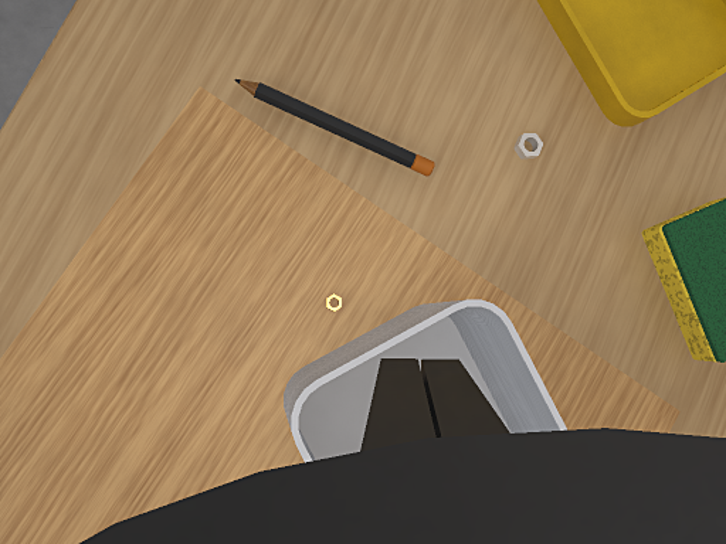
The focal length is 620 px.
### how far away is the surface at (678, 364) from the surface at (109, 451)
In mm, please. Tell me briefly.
Straight line: 385 mm.

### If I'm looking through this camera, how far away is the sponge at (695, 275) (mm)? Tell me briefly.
The sponge at (695, 275) sits about 418 mm away.

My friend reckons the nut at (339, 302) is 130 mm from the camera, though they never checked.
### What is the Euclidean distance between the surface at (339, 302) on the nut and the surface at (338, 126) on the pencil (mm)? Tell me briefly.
They're about 114 mm apart.

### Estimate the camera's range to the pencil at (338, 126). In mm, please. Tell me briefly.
The pencil at (338, 126) sits about 404 mm away.

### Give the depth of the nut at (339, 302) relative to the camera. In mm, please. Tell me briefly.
The camera is 400 mm from the nut at (339, 302).

